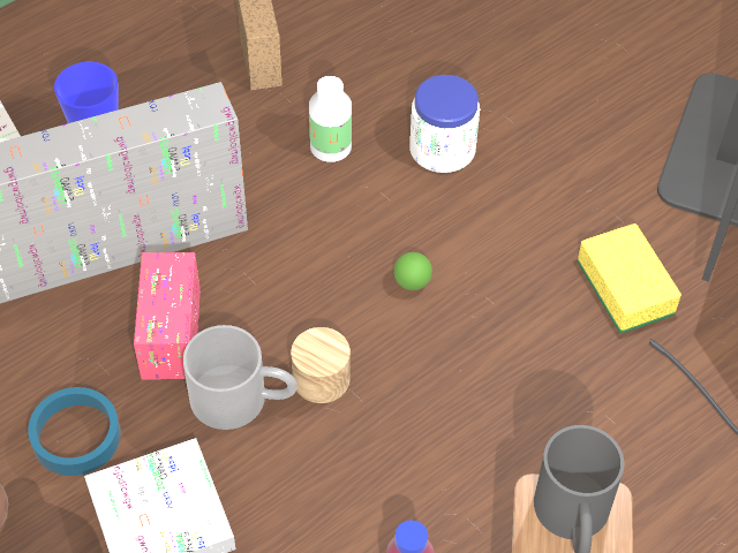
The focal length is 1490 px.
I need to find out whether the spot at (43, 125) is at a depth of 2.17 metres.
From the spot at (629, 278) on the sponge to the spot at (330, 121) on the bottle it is 0.38 metres.
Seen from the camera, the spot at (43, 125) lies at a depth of 1.81 metres.
